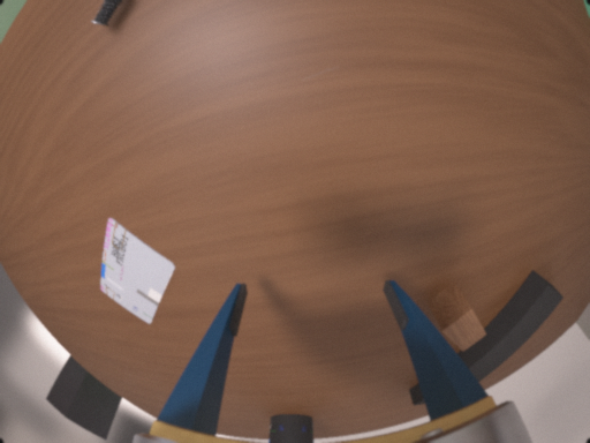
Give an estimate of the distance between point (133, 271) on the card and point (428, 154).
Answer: 188 mm
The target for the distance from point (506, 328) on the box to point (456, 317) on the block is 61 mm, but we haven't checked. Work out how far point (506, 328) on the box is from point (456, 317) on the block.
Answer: 116 mm
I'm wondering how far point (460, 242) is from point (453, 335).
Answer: 66 mm
